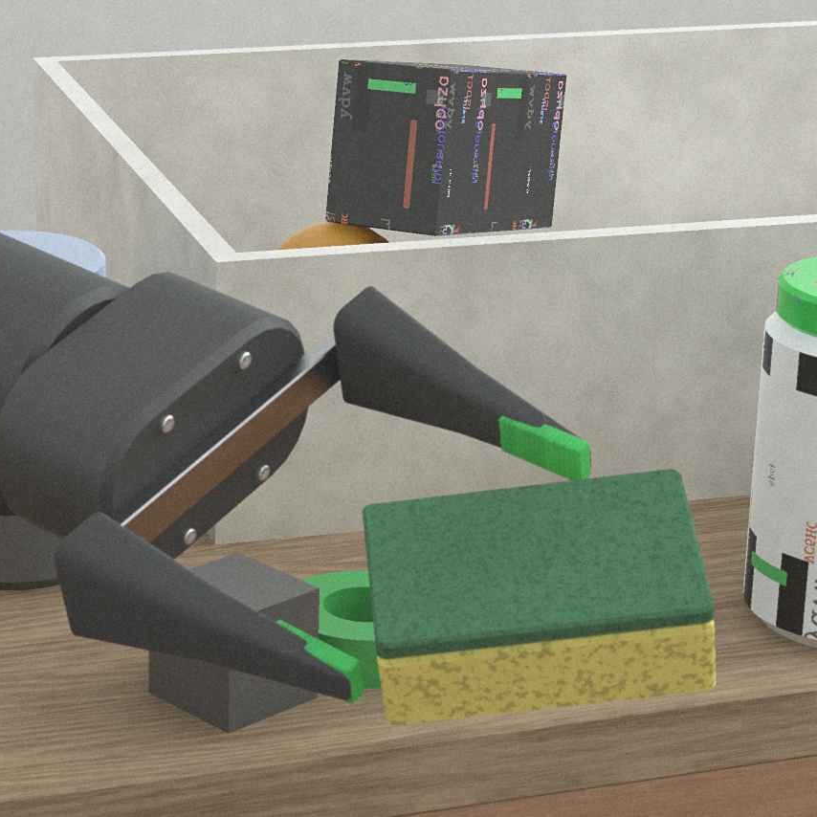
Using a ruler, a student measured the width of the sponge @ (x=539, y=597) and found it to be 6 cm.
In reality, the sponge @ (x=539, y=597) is 6 cm wide.
